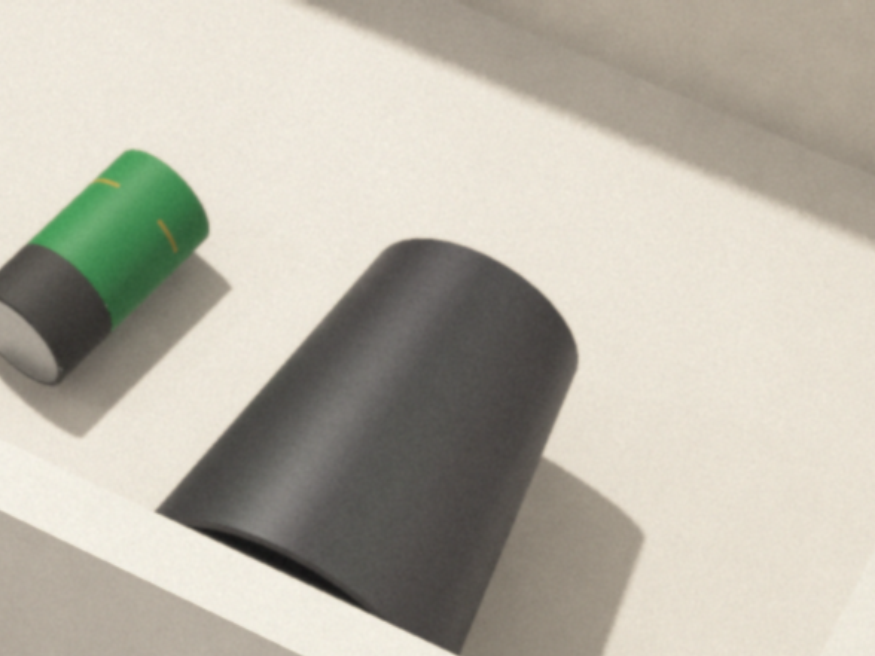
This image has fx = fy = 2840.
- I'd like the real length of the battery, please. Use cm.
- 6.8 centimetres.
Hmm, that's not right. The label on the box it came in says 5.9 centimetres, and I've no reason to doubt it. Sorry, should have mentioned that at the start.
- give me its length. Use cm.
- 5.9 centimetres.
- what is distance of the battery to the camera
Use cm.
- 65.2 centimetres.
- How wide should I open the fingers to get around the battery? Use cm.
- 2.8 centimetres.
